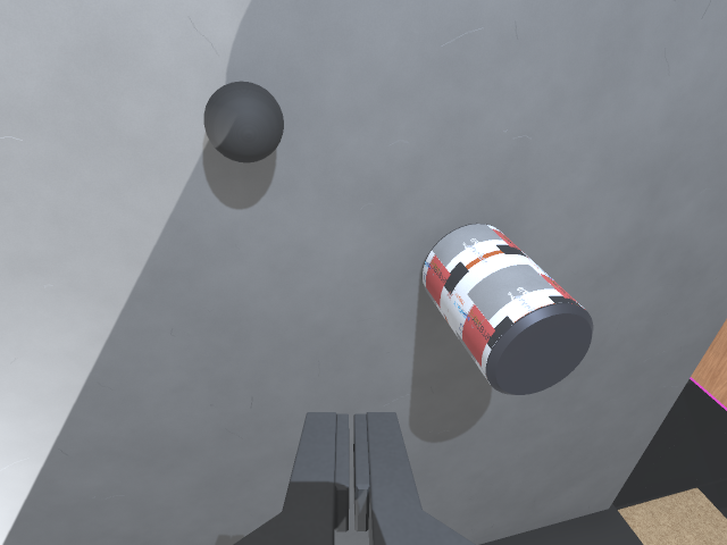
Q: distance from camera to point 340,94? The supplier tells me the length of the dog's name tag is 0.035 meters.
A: 0.288 meters
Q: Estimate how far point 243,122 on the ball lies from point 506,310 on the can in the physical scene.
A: 0.18 meters
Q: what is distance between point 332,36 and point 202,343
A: 0.224 meters
